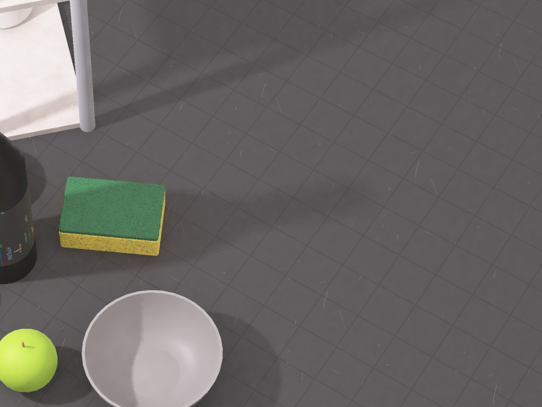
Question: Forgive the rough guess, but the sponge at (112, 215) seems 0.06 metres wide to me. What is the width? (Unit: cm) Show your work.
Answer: Depth: about 193.3 cm
Edges: (108, 250), (115, 181)
Apparent size = sqrt((115 - 108)^2 + (250 - 181)^2) = 69 px
Focal length: about 1680 px
Actual size = depth * apparent size / focal length = 193.3 * 69 / 1680 = 7.9 cm
